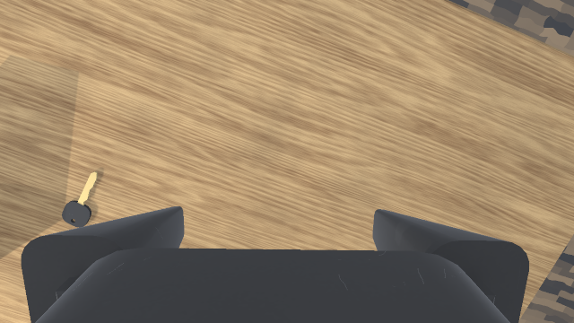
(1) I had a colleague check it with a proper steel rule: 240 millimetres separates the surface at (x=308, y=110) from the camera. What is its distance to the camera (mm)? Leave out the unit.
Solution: 240
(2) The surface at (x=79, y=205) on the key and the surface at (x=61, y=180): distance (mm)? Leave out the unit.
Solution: 21
